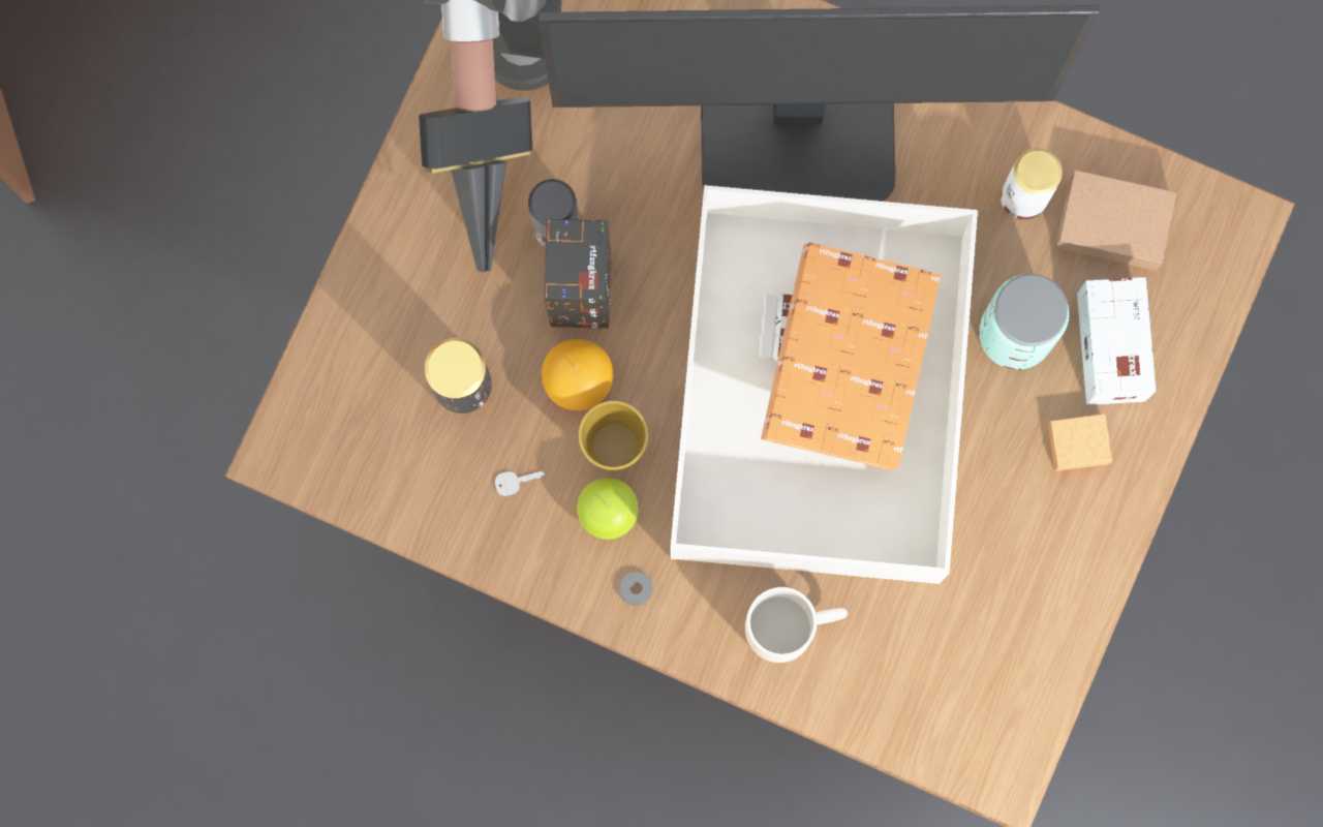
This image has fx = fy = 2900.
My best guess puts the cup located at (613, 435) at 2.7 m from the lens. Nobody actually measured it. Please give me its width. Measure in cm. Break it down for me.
Distance from the camera ≈ 321.6 cm
Edge pixels: (579, 435), (647, 435)
Size in pixels = 647 - 579 = 68 px
Real size = distance from the camera · size in pixels / focal length = 321.6 · 68 / 2900 = 7.5 cm
